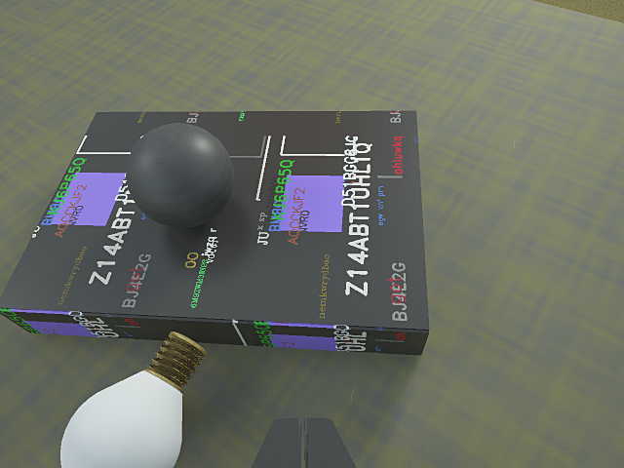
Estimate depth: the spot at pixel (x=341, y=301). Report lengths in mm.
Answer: About 174 mm from the camera.
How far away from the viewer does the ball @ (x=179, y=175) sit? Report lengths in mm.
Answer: Looks like 167 mm.
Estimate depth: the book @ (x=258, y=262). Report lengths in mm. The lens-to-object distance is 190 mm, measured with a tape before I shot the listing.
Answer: It's 190 mm away.
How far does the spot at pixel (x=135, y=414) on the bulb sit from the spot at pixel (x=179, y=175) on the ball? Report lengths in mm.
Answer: Straight line: 84 mm.
